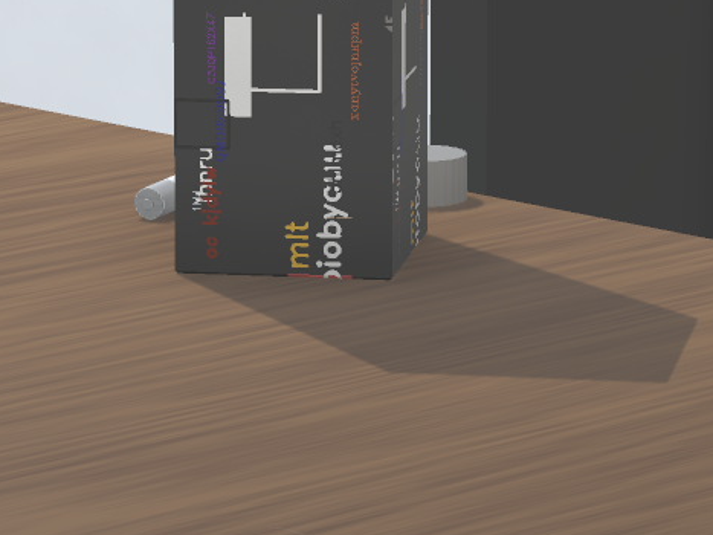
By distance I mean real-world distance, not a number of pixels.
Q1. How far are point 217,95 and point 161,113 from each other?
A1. 373 cm.

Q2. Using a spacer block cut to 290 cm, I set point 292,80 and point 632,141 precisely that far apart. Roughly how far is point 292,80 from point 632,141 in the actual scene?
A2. 290 cm.

